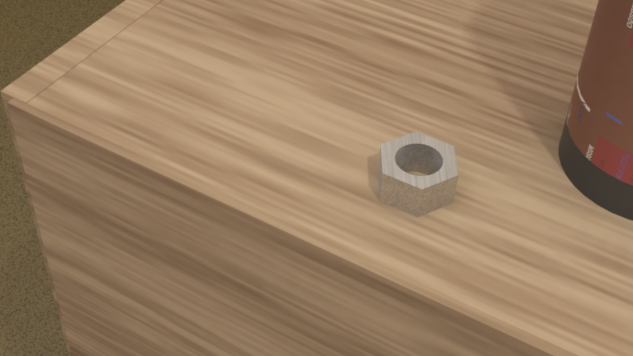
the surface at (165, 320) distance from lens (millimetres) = 397
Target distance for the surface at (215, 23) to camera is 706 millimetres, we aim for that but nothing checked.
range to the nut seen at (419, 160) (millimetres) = 333
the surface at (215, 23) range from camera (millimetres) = 402
